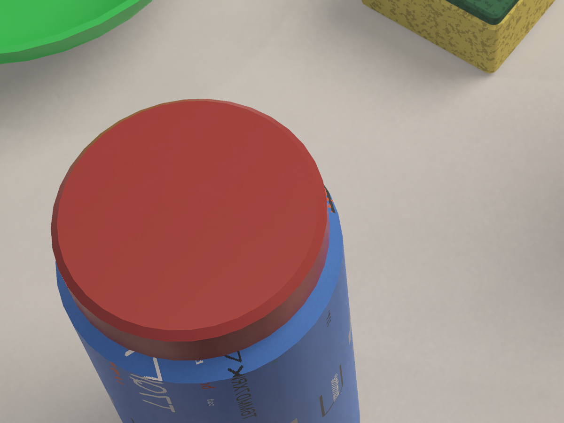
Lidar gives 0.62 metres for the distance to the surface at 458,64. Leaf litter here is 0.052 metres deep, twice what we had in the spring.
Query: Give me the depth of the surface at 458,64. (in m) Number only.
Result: 0.62
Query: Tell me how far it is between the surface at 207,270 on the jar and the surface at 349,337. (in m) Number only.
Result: 0.087
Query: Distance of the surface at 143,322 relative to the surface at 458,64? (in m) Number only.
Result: 0.289
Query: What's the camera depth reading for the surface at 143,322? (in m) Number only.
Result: 0.373
